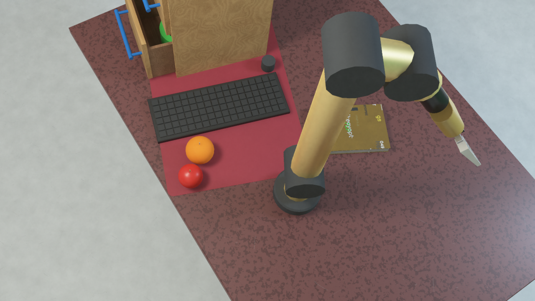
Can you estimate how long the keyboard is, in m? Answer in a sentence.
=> I'd put the keyboard at 0.35 m.
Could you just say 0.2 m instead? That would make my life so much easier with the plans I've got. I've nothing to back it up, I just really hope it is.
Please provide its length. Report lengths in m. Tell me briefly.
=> 0.35 m.
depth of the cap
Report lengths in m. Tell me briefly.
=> Roughly 1.52 m from the viewpoint.
